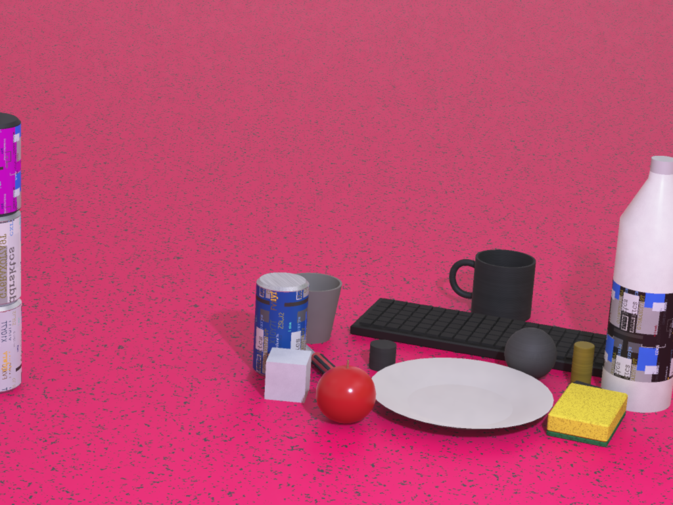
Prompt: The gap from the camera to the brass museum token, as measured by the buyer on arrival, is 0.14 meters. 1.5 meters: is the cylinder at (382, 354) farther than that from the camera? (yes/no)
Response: yes

